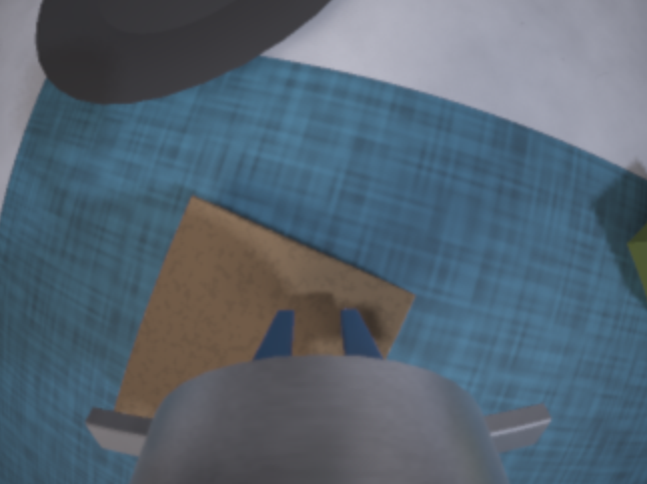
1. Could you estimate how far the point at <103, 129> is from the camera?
Approximately 0.16 m.
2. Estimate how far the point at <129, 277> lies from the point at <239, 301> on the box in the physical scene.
Approximately 0.07 m.
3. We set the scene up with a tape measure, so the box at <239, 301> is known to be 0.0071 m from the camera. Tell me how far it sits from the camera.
0.0071 m can't be right. It looks like about 0.13 m.
